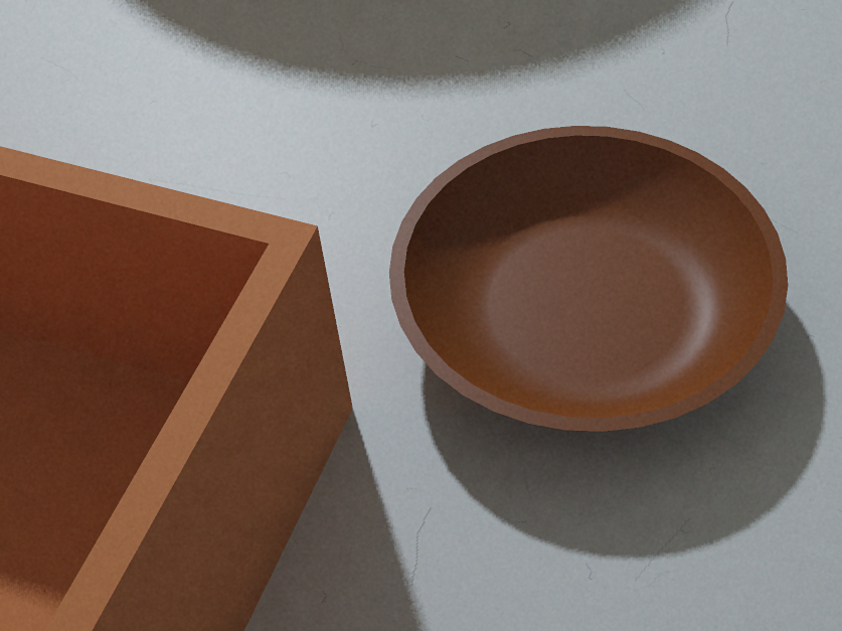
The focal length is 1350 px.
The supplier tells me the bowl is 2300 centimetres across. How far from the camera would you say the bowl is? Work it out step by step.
2300 centimetres can't be right, so I'll go by the picture.
Actual size: about 7.9 cm
Edge pixels: (389, 278), (787, 278)
Size in the image = 787 - 389 = 398 px
Depth = focal length * actual size / size in the image = 1350 * 7.9 / 398 = 26.8 cm
